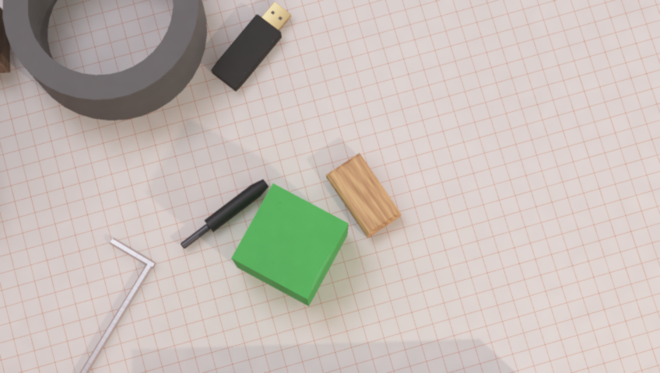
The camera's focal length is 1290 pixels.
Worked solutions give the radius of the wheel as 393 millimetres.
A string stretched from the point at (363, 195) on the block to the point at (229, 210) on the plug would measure 73 millimetres.
